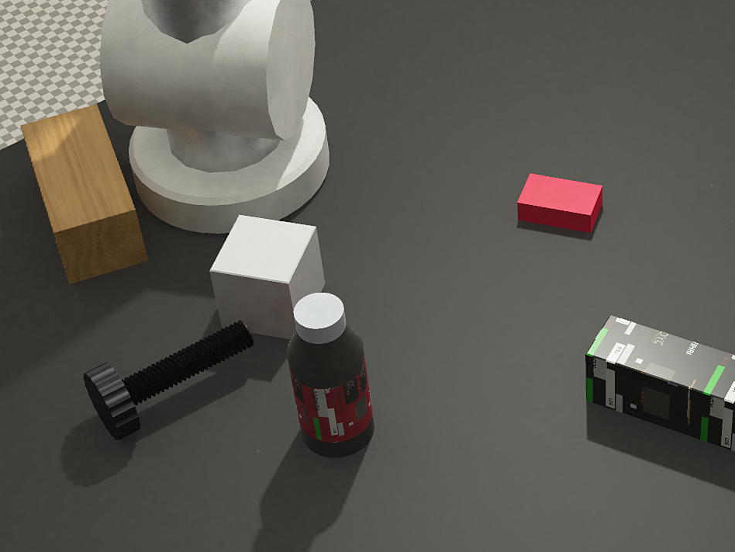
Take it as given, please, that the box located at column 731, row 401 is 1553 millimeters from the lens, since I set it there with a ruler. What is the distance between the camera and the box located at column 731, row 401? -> 1553 millimeters
